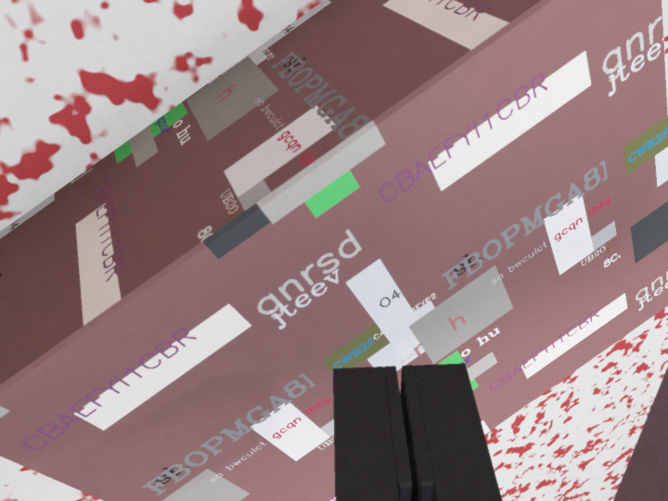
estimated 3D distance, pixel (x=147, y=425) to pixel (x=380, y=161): 7 cm
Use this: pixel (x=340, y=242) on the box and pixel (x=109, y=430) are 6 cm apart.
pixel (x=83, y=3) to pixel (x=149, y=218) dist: 5 cm
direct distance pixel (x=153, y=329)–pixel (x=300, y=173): 4 cm
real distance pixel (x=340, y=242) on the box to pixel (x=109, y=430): 6 cm
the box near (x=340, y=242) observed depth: 11 cm
